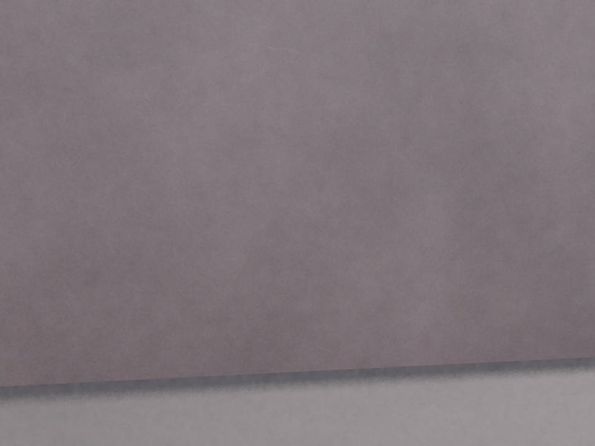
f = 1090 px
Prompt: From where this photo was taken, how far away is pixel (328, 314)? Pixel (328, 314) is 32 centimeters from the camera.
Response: That's 32 centimeters.

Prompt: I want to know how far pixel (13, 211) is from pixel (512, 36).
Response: 15 centimeters

